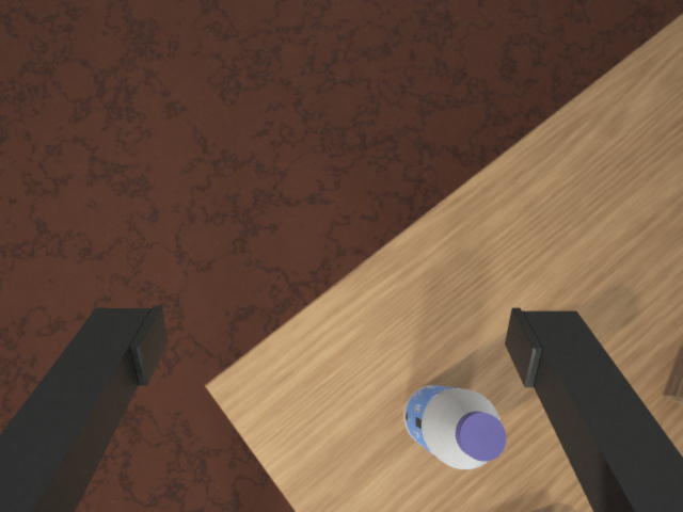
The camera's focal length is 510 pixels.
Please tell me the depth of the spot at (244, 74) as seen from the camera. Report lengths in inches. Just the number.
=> 58.2
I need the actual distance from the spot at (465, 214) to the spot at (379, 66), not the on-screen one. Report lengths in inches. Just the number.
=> 42.9
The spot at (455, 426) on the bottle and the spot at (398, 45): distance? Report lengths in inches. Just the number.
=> 54.3
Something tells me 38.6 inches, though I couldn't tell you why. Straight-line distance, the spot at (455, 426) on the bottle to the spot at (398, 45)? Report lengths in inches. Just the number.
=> 54.3
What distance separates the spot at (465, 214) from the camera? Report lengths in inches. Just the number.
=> 21
